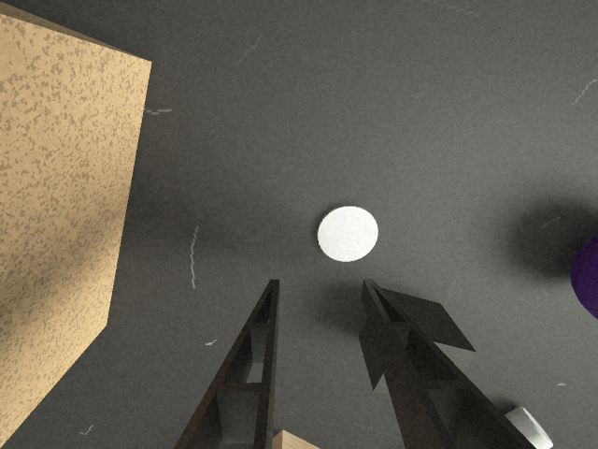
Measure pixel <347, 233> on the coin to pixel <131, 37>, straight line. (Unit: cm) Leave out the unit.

9.5

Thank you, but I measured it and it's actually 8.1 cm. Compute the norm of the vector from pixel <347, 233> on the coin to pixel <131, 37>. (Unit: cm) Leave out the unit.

8.1

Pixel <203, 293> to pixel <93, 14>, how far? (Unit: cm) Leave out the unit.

8.6

